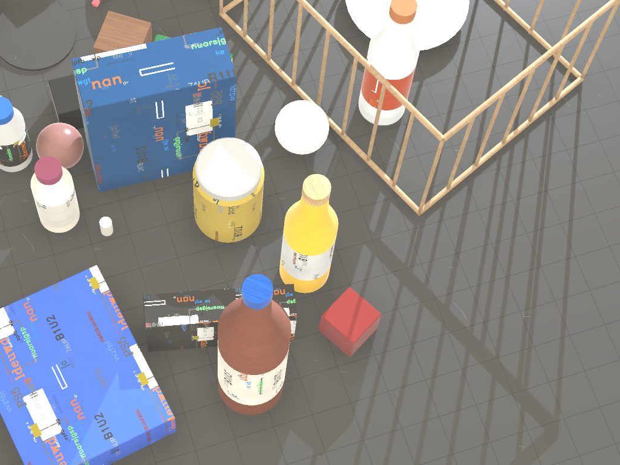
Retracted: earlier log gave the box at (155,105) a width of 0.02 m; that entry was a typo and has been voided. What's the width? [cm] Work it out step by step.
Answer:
Distance from the camera ≈ 153.7 cm
Edges: (83, 125), (235, 93)
Size in pixels = √((235 − 83)² + (125 − 93)²) = 155 px
Focal length ≈ 1380 px
Physical size = distance from the camera × size in pixels / focal length = 153.7 × 155 / 1380 = 17.3 cm
